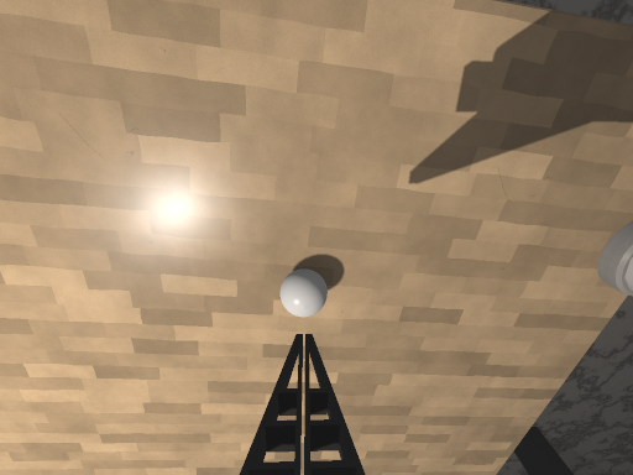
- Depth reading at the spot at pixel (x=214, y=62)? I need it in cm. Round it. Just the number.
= 18
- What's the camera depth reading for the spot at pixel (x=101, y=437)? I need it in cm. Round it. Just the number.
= 34
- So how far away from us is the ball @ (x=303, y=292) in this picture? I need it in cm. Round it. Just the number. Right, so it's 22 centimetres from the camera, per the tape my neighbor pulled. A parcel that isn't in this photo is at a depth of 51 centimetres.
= 22
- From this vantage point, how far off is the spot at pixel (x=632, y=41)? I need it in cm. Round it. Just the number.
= 19
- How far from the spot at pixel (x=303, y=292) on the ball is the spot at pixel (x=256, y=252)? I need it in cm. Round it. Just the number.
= 6
